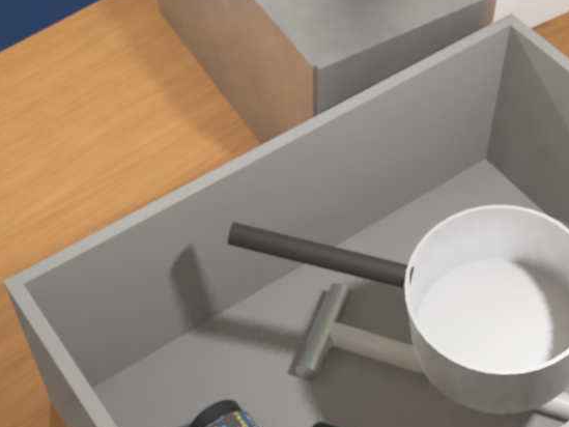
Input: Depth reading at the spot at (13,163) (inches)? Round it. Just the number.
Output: 52
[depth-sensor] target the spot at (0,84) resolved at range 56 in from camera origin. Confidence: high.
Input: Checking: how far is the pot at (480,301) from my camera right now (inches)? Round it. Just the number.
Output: 42
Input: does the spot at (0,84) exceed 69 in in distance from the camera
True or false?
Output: False
